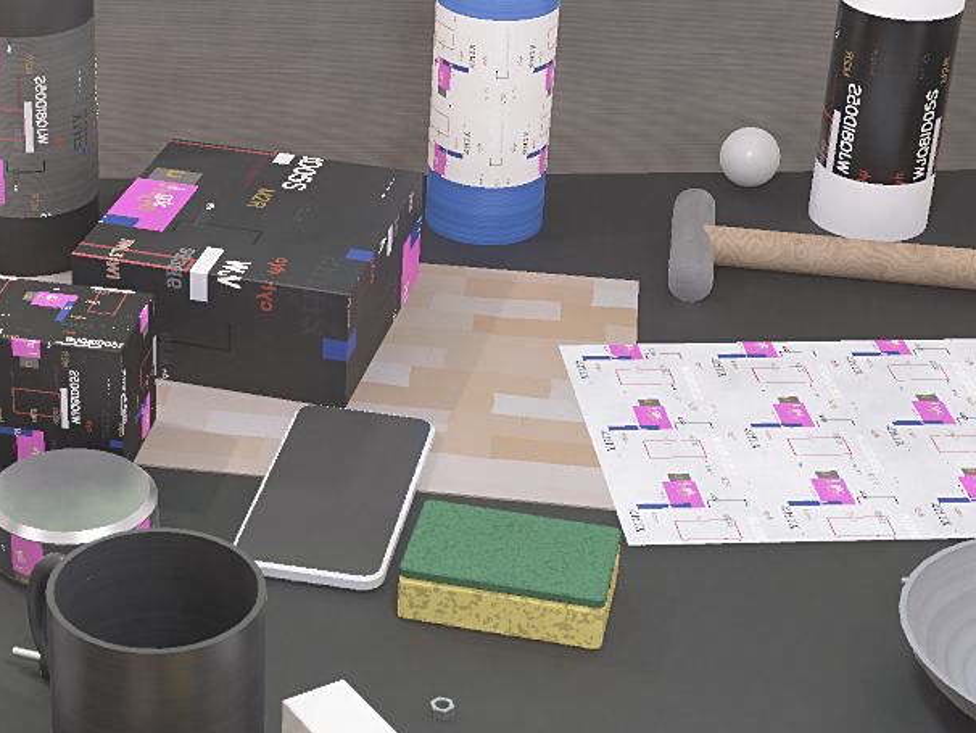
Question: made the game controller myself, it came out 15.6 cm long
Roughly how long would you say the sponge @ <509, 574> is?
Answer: 9.9 cm

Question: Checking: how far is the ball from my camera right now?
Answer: 148.1 cm

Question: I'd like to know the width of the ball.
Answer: 3.8 cm

